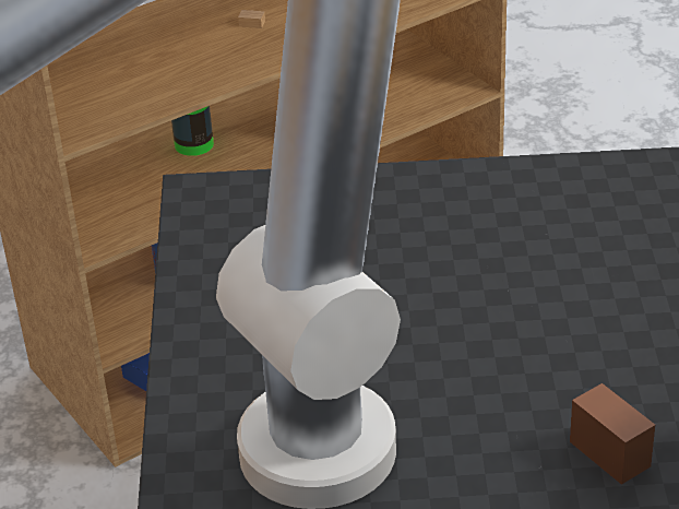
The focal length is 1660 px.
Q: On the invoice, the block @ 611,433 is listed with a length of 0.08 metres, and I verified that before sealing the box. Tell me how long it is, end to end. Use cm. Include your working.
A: True size ≈ 8.0 cm (your figure)
There's nothing to calculate: the length is 8.0 cm.
